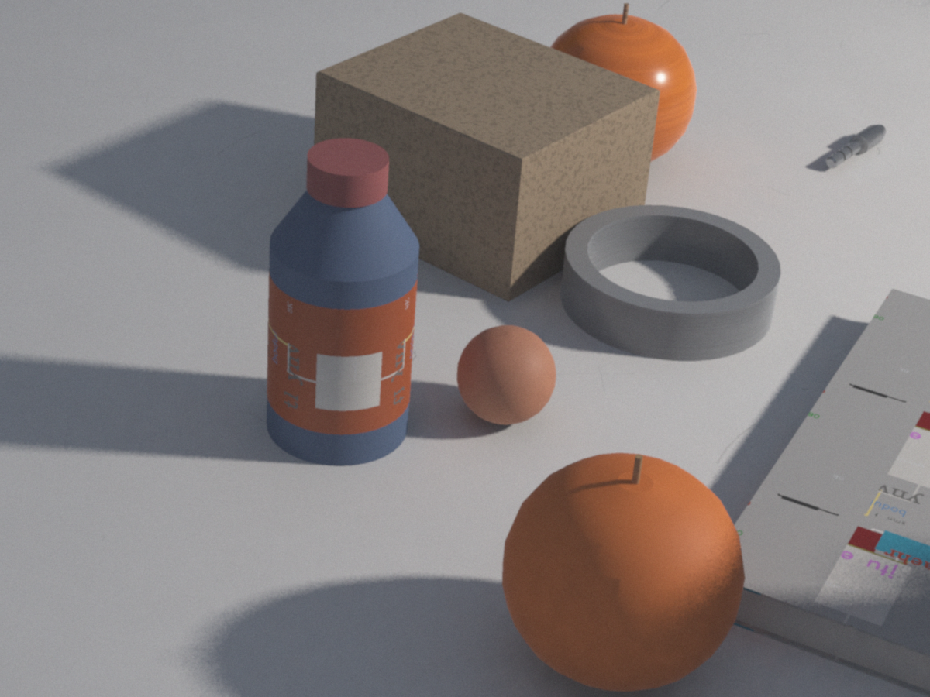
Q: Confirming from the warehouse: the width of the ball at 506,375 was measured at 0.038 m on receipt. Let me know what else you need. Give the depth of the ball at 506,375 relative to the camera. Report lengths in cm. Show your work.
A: Actual size = 3.8 cm (from the question)
Edge pixels: (456, 374), (556, 374)
Size in pixels = 556 − 456 = 100 px
Focal length ≈ 1950 px
Depth = focal length × actual size ÷ size in pixels = 1950 × 3.8 ÷ 100 = 74.1 cm
